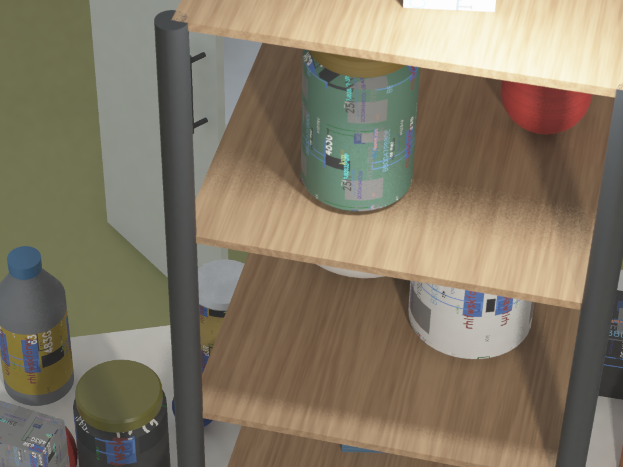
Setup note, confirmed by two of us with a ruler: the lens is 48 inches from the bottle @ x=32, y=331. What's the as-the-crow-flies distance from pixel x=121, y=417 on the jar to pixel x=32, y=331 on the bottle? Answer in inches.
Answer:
It comes to 4.6 inches.
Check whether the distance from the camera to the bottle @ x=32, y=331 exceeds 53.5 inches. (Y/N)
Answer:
N.
